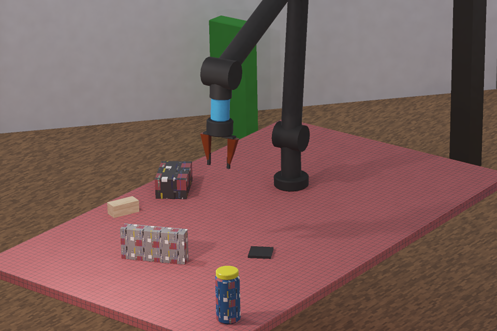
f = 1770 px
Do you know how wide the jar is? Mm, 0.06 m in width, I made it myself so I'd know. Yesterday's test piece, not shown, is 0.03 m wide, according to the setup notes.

0.06 m

